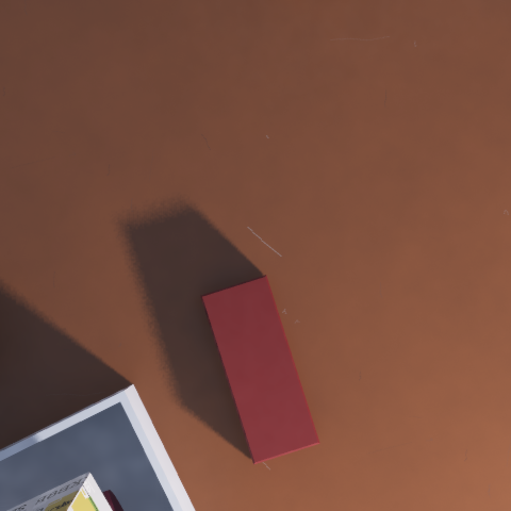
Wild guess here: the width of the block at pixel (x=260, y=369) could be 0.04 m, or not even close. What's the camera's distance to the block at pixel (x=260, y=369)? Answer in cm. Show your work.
Real size ~ 5.0 cm
Opposite edges: (226, 380), (293, 358)
Size in the image = sqrt((293 - 226)**2 + (380 - 358)**2) = 71 px
Focal length ~ 1690 px
Depth = focal length * real size / size in the image = 1690 * 5.0 / 71 = 119.0 cm
